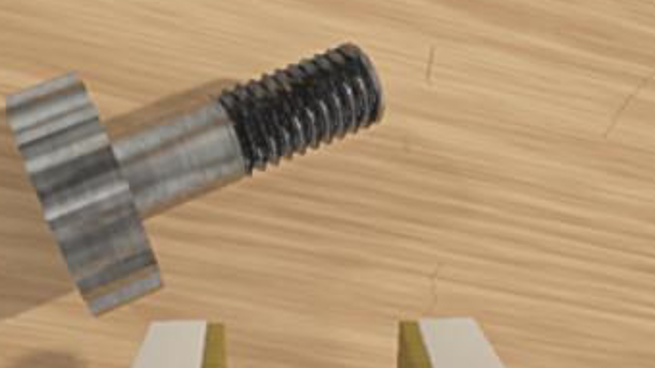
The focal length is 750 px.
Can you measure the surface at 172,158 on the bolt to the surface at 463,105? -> about 7.1 centimetres
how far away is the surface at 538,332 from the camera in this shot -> about 16.5 centimetres
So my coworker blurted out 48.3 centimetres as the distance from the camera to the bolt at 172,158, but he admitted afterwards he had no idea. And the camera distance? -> about 11.6 centimetres
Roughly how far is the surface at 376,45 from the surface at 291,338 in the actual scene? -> about 6.2 centimetres
